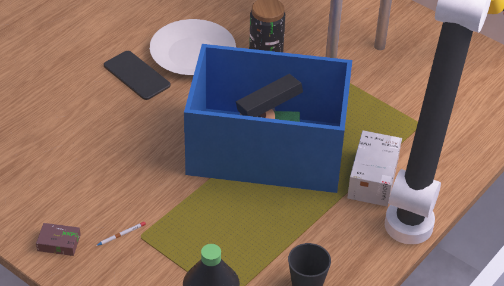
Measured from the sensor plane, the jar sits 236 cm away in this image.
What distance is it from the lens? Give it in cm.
236 cm.

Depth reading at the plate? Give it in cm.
248 cm.

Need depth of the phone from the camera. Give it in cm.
239 cm.

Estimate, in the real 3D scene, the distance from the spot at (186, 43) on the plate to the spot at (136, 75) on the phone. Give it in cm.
15 cm.

